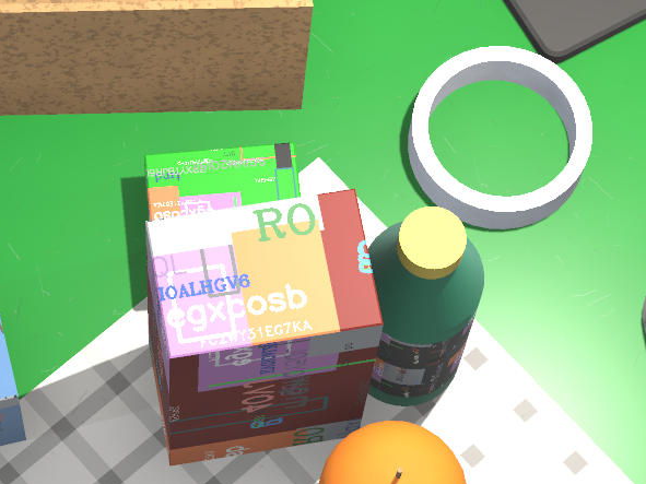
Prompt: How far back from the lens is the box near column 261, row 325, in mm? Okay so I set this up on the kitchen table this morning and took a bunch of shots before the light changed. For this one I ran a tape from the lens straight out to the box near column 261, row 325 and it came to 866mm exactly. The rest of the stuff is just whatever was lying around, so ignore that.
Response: 866mm

